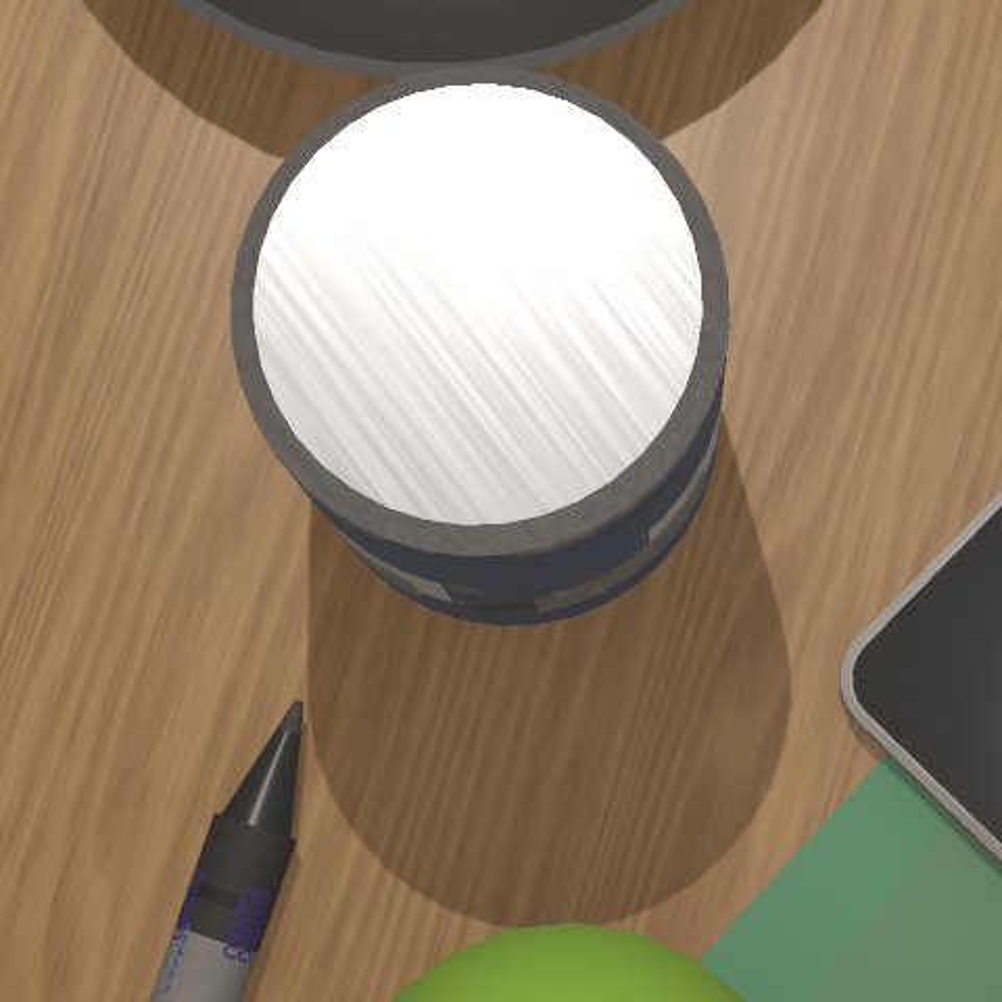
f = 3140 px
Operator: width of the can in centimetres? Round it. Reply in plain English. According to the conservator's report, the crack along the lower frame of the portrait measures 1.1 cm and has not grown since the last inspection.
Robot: My estimate is 7 cm.
